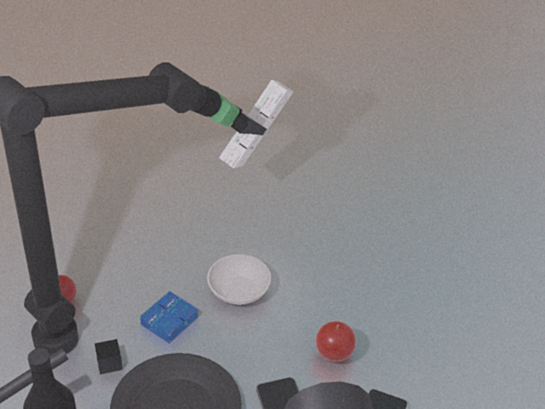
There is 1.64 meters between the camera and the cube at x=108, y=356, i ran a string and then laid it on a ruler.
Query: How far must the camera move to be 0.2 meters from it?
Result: 1.44 meters
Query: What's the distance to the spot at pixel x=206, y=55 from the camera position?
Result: 2.42 meters
